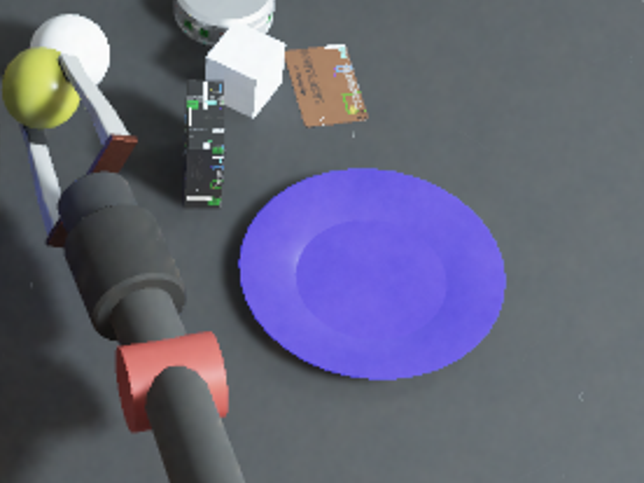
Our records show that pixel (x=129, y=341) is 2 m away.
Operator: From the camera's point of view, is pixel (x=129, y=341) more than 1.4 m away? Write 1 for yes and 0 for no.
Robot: 1
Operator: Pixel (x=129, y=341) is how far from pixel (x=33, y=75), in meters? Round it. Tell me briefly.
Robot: It comes to 0.3 m.
